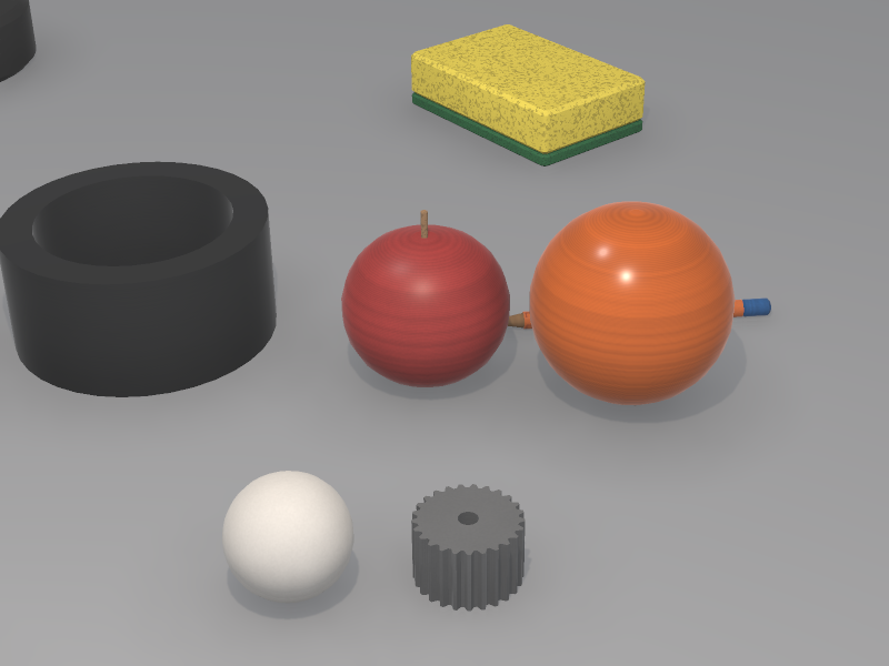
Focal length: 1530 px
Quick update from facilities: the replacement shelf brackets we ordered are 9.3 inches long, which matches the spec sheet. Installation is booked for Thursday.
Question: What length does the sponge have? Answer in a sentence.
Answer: My estimate is 4.7 inches.

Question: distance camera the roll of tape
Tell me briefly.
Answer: 21.6 inches from the camera.

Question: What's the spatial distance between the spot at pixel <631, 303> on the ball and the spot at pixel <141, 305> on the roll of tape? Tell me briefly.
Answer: Estimated: 6.9 inches.

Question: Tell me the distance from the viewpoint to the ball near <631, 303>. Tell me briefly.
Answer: 20.2 inches.

